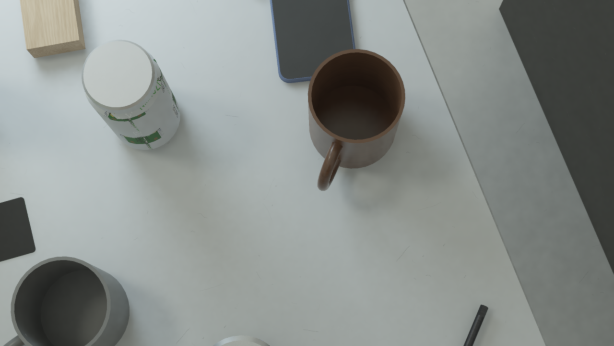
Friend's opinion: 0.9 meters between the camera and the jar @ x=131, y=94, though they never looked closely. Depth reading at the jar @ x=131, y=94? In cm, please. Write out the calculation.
Actual span ≈ 6.2 cm
Edge pixels: (97, 112), (164, 77)
Span in pixels = sqrt((164 - 97)^2 + (112 - 77)^2) = 76 px
Focal length ≈ 990 px
Distance = focal length * actual span / span in pixels = 990 * 6.2 / 76 = 80.8 cm
